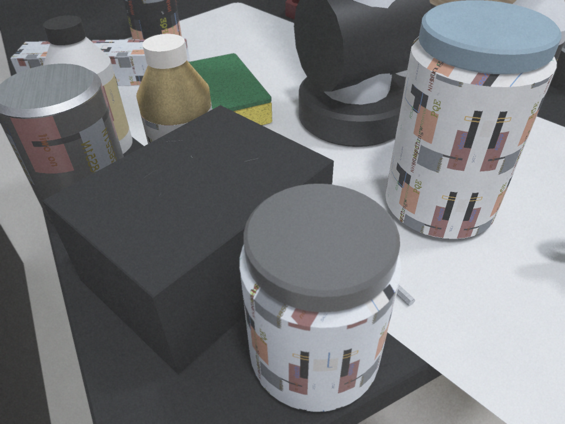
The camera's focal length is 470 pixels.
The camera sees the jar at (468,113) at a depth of 29 centimetres.
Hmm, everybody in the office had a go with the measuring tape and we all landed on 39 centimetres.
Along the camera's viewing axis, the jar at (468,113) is 39 centimetres out.
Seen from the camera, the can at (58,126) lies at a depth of 43 centimetres.
